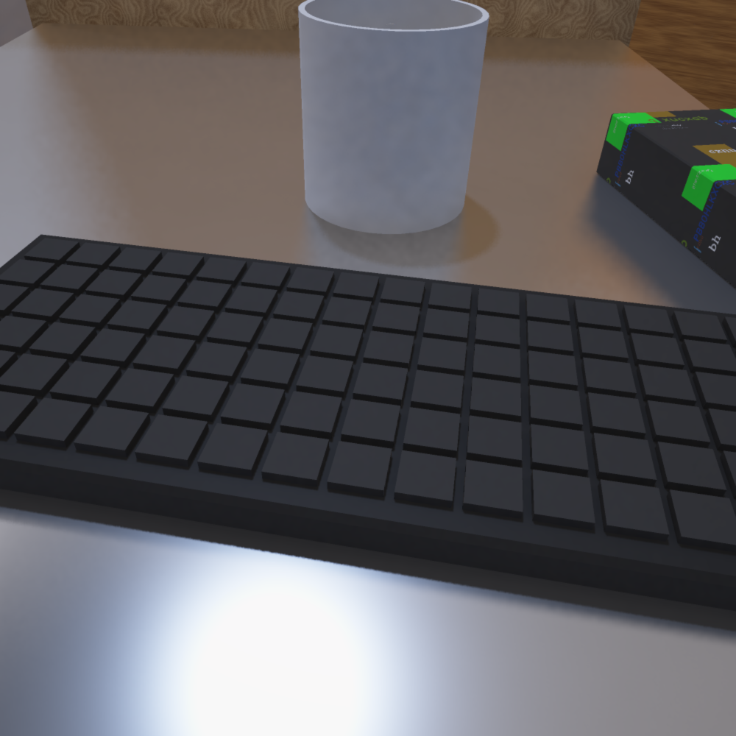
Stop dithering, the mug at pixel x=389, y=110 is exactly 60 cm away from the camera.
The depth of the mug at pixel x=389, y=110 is 60 cm.
